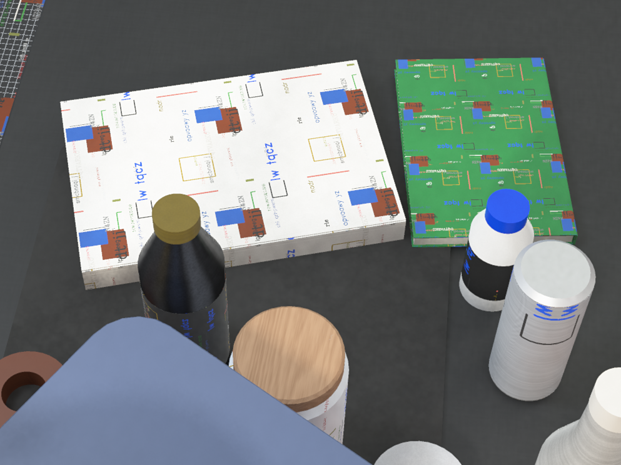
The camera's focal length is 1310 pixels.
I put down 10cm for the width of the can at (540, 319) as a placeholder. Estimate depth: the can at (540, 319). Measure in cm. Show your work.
Real span ≈ 5.2 cm
Opposite edges: (503, 307), (577, 332)
Span in the image = √((577 - 503)² + (332 - 307)²) = 78 px
Depth = focal length × real span / span in the image = 1310 × 5.2 / 78 = 87.3 cm
